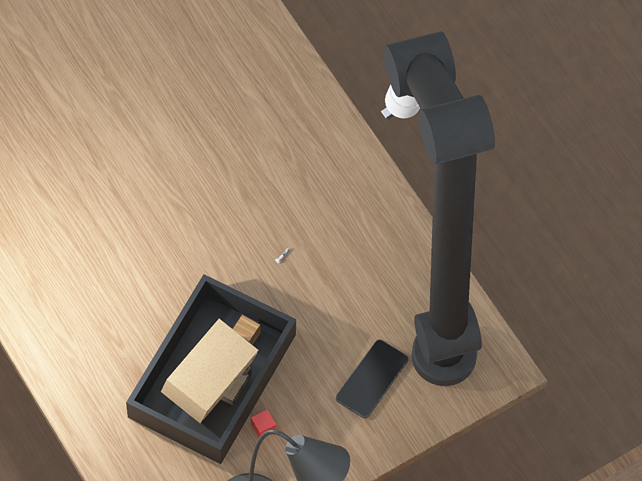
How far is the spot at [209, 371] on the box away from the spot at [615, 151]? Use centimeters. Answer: About 162 cm.
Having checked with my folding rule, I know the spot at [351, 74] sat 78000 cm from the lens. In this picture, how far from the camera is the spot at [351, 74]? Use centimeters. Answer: 78000 cm can't be right. It looks like about 617 cm.
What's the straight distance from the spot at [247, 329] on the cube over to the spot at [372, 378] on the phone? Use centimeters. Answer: About 25 cm.
